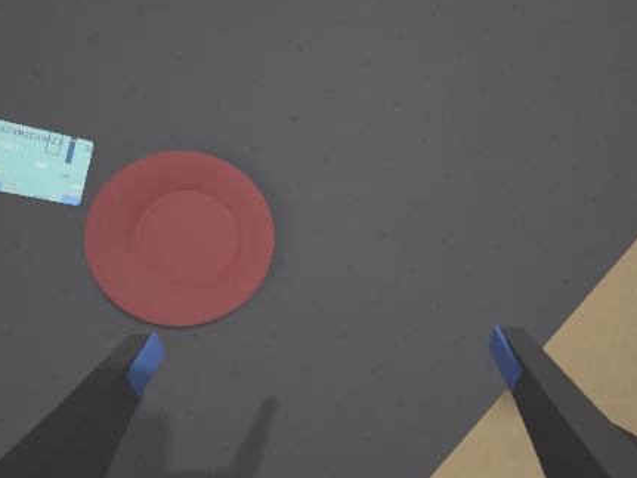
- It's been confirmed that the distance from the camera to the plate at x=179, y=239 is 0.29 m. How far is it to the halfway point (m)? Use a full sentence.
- That comes to 0.145 m.
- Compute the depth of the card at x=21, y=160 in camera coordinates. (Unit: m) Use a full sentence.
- The card at x=21, y=160 sits 0.268 m from the camera.
